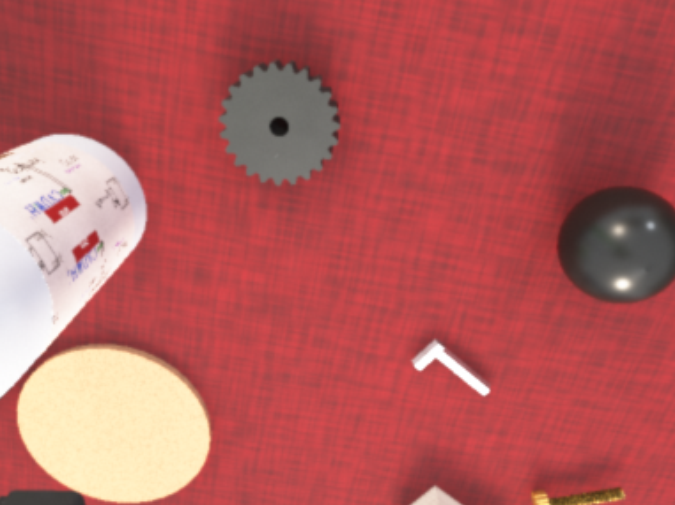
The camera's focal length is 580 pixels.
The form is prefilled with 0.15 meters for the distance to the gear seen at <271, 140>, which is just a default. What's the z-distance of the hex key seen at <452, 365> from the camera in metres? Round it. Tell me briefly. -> Approximately 0.25 meters.
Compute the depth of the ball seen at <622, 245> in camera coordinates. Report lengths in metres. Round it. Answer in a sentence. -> Its depth is about 0.19 meters.
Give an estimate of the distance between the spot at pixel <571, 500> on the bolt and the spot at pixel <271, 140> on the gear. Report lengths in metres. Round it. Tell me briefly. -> Close to 0.22 meters.
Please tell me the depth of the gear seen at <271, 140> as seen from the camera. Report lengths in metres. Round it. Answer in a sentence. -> I'd estimate 0.2 meters.
